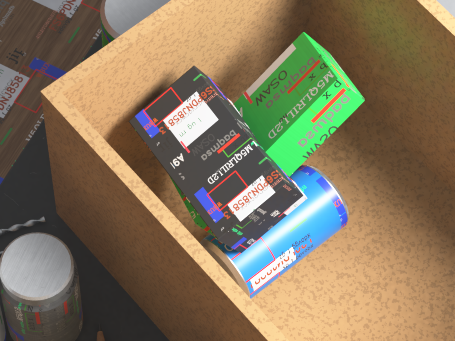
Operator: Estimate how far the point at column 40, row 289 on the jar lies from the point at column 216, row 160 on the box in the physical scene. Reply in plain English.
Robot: Around 18 centimetres, point to point.
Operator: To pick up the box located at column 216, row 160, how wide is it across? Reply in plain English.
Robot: Maybe 8 centimetres.
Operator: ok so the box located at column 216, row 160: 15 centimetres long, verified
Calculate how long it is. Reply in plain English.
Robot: 15 centimetres end to end.
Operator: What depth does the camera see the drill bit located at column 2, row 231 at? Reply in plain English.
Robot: It's 163 centimetres away.
